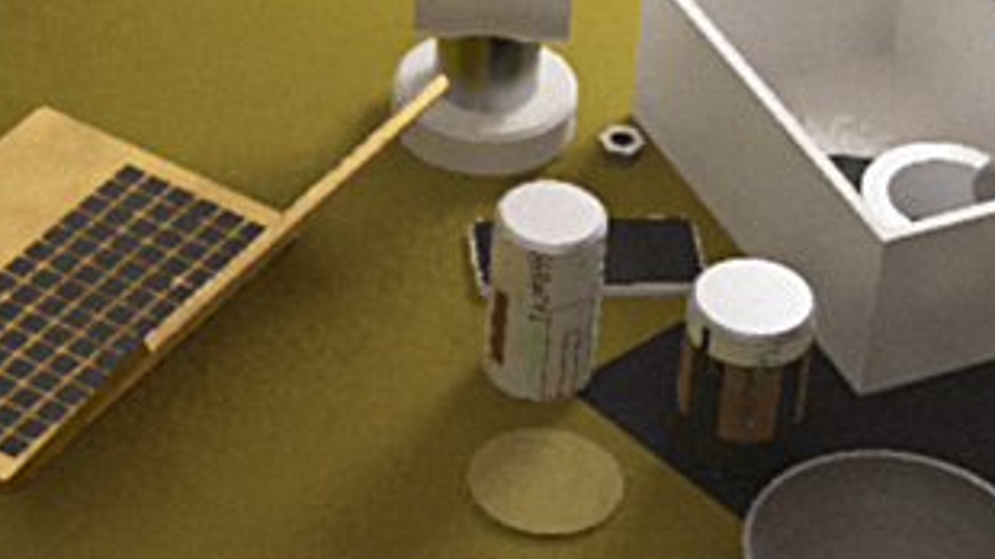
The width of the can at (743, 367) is 7 cm.
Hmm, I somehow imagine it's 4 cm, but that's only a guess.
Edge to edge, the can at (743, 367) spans 7 cm.
